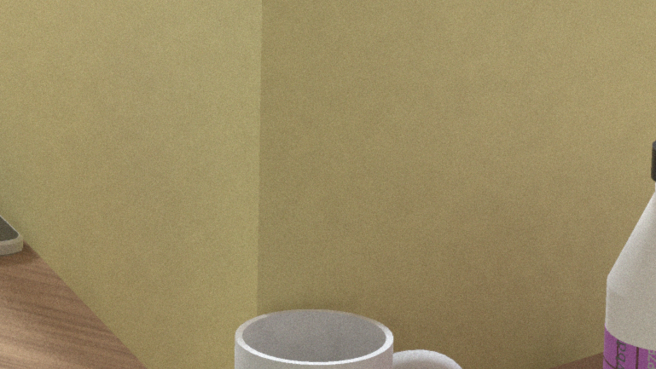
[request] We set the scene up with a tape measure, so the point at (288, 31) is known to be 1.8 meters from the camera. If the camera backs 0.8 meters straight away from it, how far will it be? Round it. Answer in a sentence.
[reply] It works out to 2.6 meters.
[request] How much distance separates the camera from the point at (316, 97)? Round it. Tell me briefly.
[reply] 1.8 meters.
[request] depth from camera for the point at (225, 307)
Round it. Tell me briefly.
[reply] 1.9 meters from the camera.
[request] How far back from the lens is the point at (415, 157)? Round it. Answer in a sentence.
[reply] It's 1.8 meters away.
